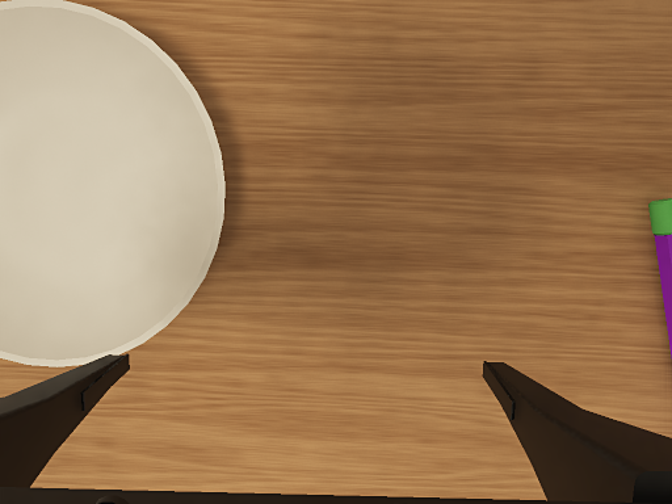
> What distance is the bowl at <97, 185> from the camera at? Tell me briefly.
Maybe 232 millimeters.
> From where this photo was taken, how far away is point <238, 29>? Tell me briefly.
227 millimeters from the camera.
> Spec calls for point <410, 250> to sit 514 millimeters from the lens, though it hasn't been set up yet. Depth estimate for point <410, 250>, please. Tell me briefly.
Roughly 234 millimeters.
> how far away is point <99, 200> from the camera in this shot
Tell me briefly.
It's about 233 millimeters away.
